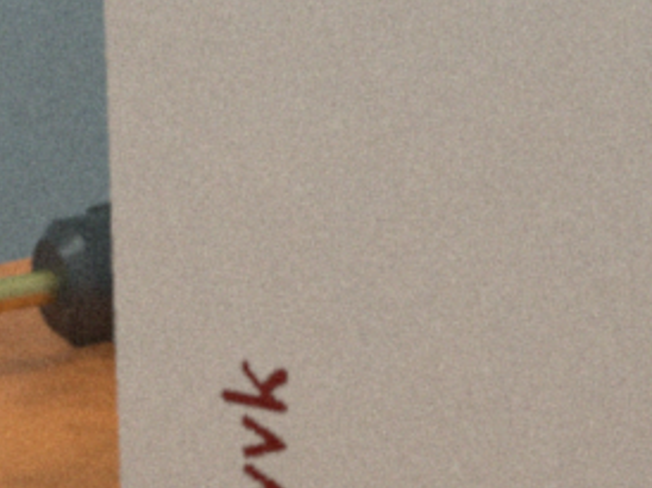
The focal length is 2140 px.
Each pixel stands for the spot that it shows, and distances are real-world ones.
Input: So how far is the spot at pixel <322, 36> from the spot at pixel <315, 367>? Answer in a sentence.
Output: Between the spot at pixel <322, 36> and the spot at pixel <315, 367>, the distance is 3.4 cm.
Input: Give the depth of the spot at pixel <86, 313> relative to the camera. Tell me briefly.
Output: The spot at pixel <86, 313> sits 34 cm from the camera.
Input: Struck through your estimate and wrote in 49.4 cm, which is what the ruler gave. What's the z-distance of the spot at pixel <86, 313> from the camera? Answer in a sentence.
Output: Along the camera's viewing axis, the spot at pixel <86, 313> is 49.4 cm out.
